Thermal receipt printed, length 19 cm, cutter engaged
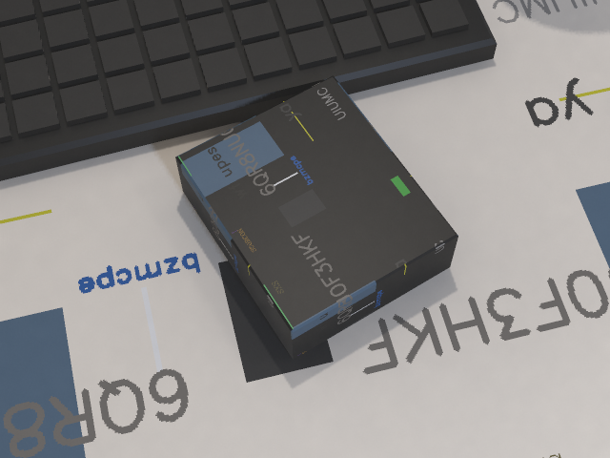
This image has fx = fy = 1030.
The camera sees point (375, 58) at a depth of 41.9 cm.
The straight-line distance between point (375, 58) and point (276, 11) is 4.7 cm.
